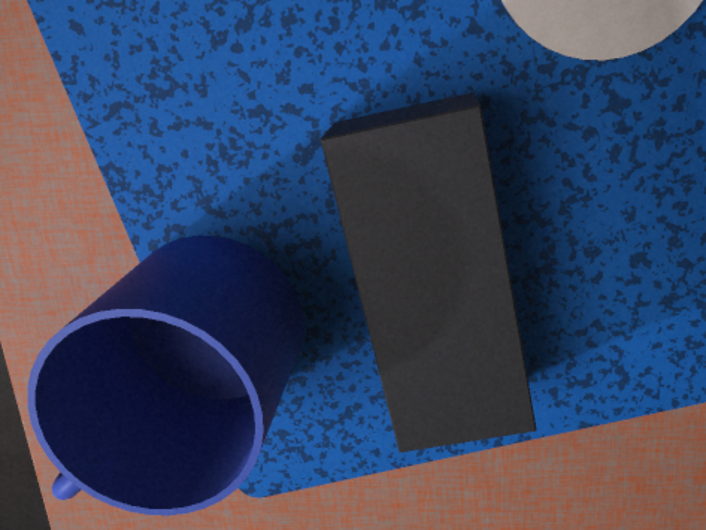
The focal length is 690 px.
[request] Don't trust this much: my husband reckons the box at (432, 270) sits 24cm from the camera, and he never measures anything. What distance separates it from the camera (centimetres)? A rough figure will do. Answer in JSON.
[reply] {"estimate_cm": 27}
